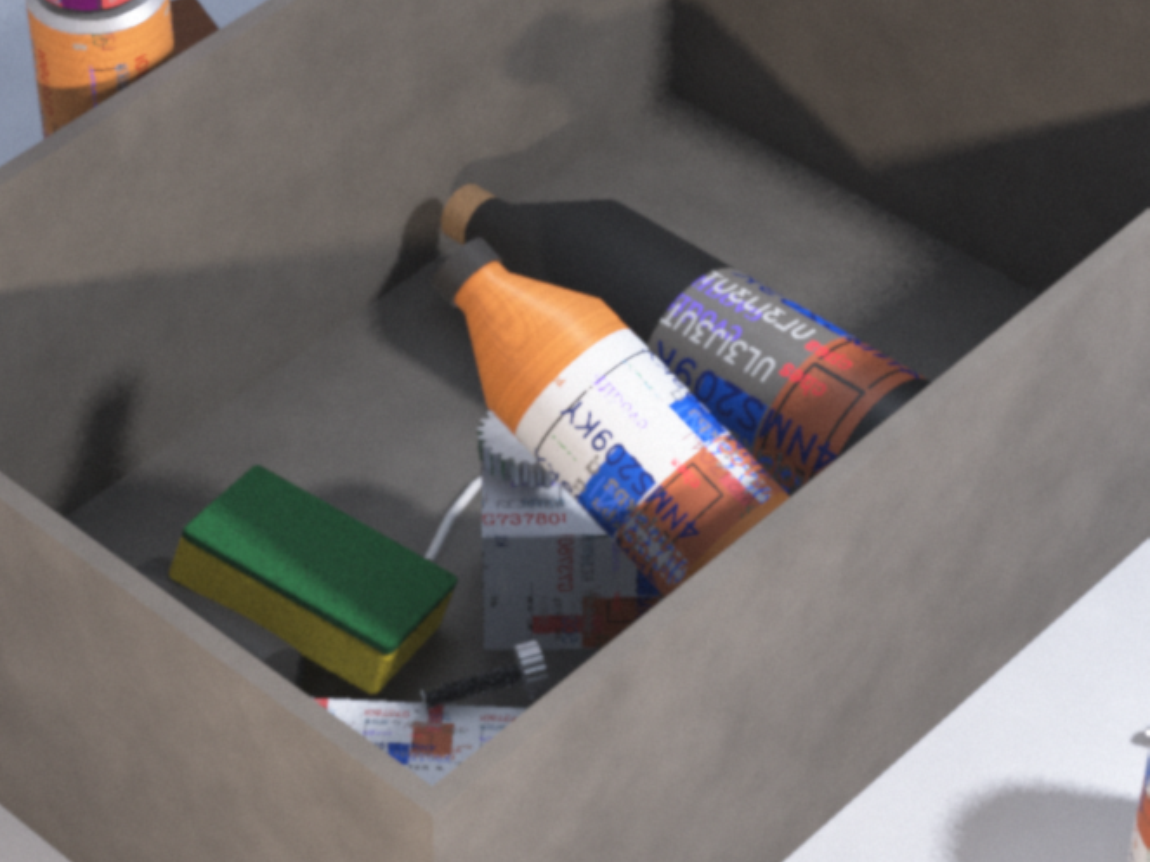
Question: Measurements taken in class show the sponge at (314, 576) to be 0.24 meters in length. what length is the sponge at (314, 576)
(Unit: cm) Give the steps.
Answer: Real size: about 24.0 cm, as given
So the length is 24.0 cm.
